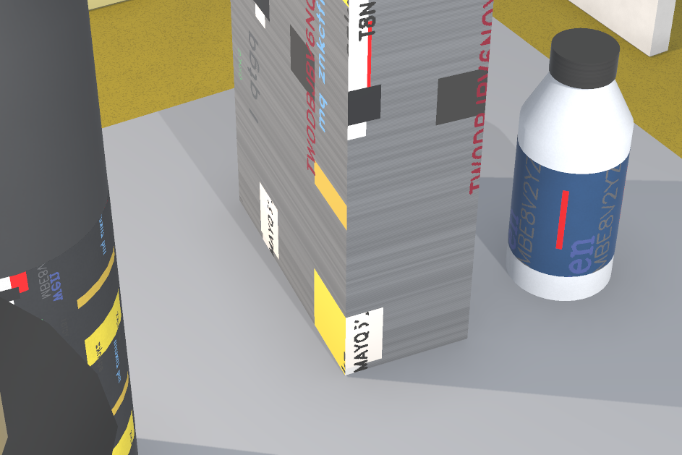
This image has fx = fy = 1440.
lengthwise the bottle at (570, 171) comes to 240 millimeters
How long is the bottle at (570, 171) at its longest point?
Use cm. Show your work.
Actual span ≈ 24.0 cm (your figure)
Answer: 24.0 cm
